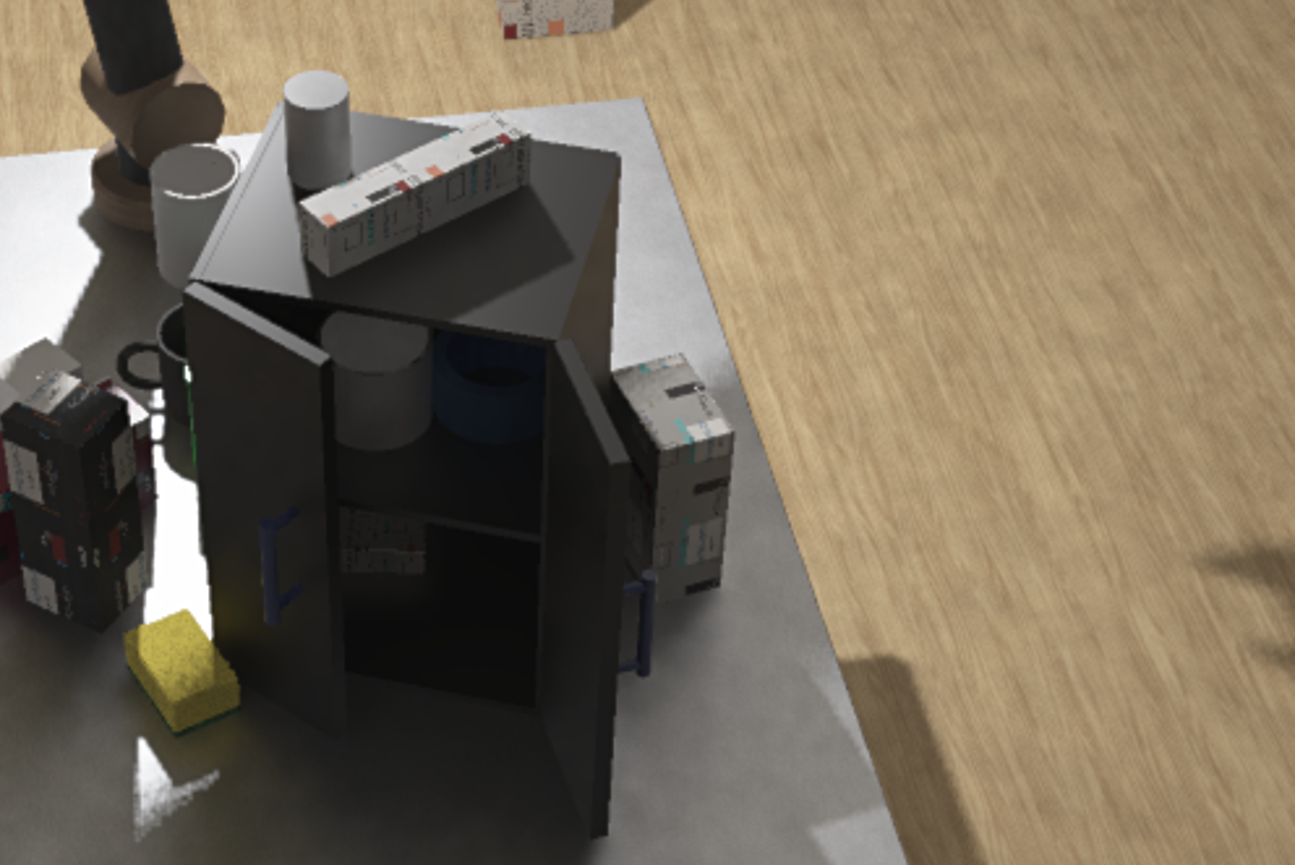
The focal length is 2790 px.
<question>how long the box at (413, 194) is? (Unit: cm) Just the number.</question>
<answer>18</answer>
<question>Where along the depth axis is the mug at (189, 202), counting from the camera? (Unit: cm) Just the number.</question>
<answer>245</answer>
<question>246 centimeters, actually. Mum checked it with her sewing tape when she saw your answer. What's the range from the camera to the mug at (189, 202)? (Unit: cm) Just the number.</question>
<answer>246</answer>
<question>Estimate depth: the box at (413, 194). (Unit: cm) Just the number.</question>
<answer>195</answer>
